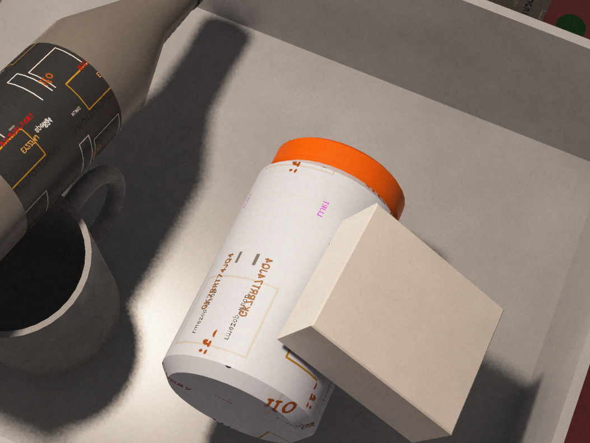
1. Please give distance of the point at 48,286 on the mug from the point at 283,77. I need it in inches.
7.5 in
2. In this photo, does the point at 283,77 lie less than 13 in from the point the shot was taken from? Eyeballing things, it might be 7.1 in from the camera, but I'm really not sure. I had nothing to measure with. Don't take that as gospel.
No
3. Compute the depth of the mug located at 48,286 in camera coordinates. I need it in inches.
23.7 in
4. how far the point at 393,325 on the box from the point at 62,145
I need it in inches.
6.7 in
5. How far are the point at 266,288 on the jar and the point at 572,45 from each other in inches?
8.1 in
